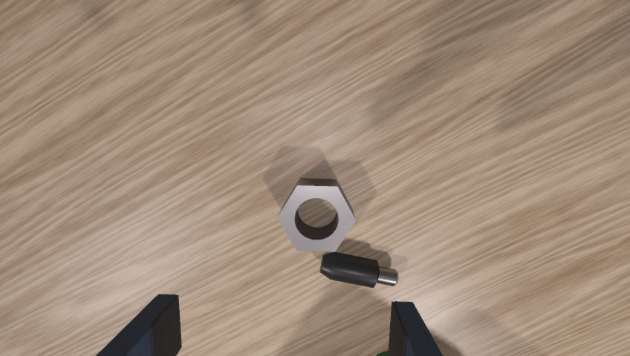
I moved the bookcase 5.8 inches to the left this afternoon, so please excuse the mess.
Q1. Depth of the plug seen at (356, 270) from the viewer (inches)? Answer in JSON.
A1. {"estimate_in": 7.4}

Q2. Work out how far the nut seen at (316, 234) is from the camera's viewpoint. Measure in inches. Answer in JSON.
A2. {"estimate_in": 7.4}

